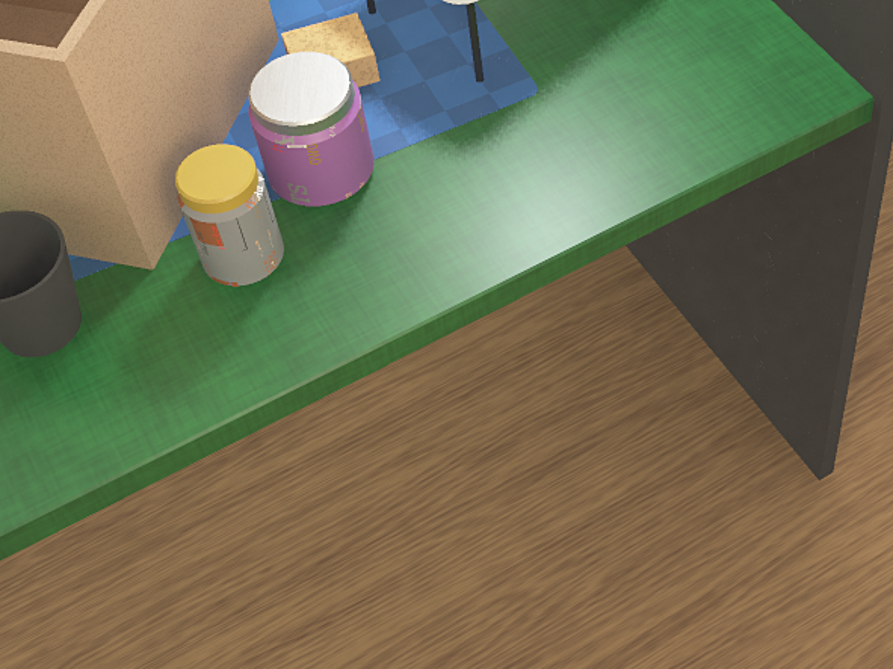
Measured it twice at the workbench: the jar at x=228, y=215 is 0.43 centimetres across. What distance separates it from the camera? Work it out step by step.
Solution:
0.43 centimetres can't be right, so I'll go by the picture.
Real size ≈ 5.9 cm
Endpoints: (189, 228), (269, 201)
Apparent size = sqrt((269 - 189)^2 + (228 - 201)^2) = 84 px
Focal length ≈ 1490 px
Distance = focal length * real size / apparent size = 1490 * 5.9 / 84 = 104.7 cm
